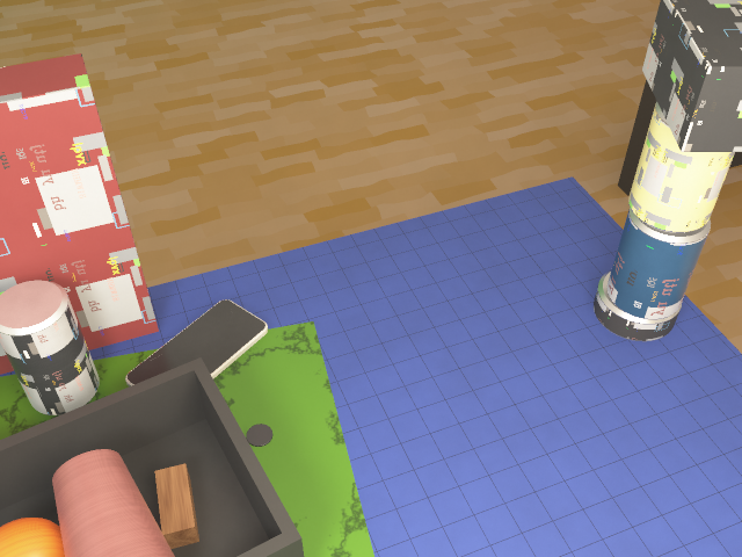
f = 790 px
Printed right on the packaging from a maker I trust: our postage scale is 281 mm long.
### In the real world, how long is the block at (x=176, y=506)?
Maybe 66 mm.

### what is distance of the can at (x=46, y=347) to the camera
687 mm, roughly.

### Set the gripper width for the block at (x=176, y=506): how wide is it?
I'd estimate 27 mm.

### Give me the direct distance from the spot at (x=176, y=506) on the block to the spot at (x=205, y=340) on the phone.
approx 199 mm

